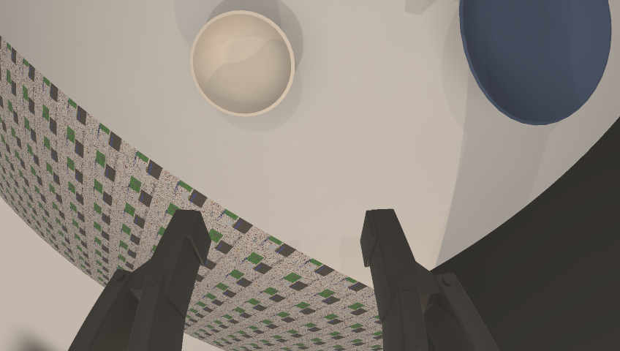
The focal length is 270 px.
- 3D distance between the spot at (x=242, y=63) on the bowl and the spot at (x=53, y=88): 202 cm
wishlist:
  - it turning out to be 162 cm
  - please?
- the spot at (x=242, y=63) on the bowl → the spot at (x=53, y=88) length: 202 cm
